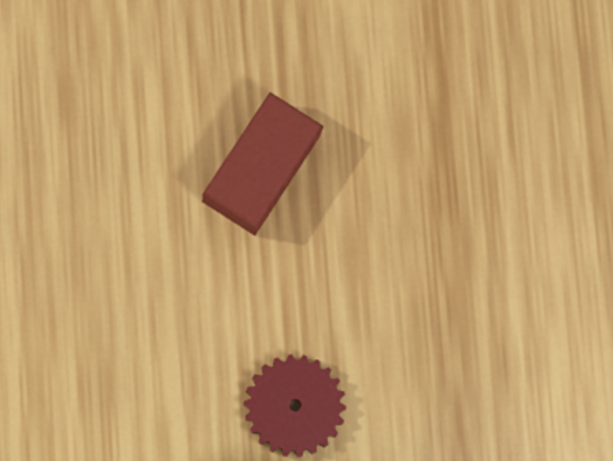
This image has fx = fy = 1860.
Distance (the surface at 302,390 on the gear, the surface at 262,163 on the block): 11.3 centimetres
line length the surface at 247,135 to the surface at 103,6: 10.6 centimetres
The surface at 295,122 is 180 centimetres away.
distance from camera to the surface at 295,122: 180 centimetres
